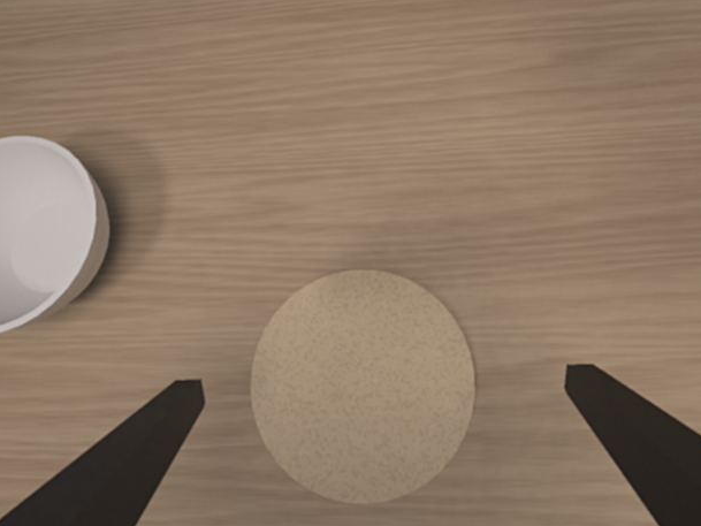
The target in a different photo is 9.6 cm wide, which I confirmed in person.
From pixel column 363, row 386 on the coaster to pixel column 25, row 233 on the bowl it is 19.7 cm.
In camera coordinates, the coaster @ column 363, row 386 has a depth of 17.7 cm.
